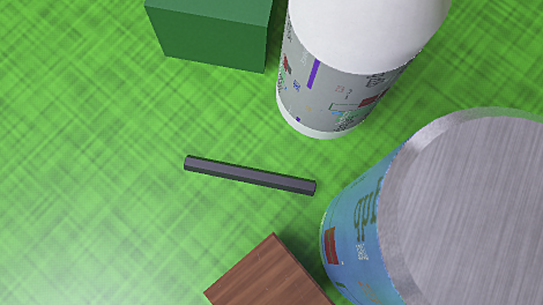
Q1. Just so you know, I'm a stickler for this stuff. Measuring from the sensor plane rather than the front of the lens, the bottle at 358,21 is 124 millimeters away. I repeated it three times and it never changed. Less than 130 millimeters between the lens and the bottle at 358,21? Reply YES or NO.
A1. YES

